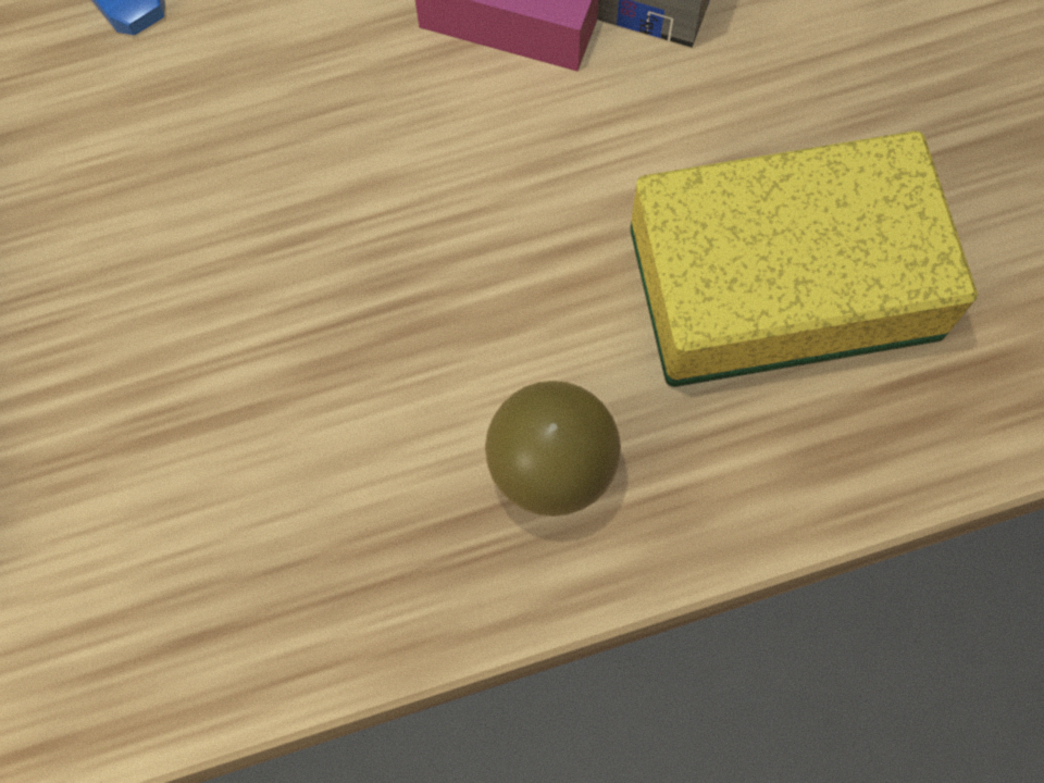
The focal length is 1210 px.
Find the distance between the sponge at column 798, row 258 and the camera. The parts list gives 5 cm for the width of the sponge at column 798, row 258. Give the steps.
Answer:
Physical size = 5.0 cm (as stated)
Edges: (785, 153), (821, 362)
Size in pixels = √((821 − 785)² + (362 − 153)²) = 212 px
Depth = focal length × physical size / size in pixels = 1210 × 5.0 / 212 = 28.5 cm
